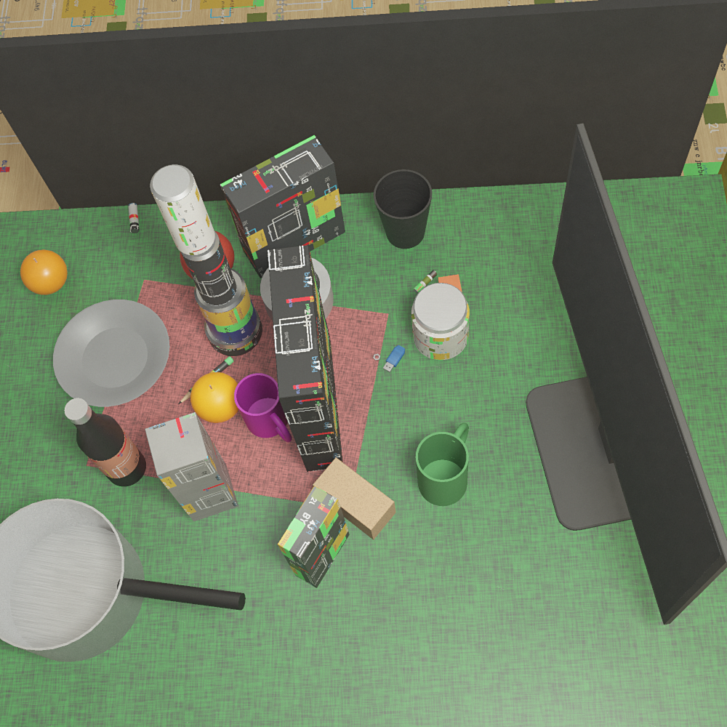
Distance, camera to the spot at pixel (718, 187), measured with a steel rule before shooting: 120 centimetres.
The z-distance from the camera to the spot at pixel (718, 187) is 120 centimetres.
